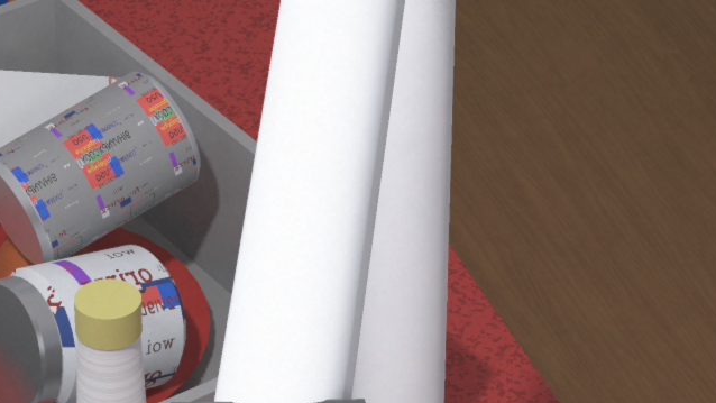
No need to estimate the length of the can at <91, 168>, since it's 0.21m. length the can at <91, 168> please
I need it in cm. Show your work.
True span ≈ 21.0 cm, as given
So the length is 21.0 cm.
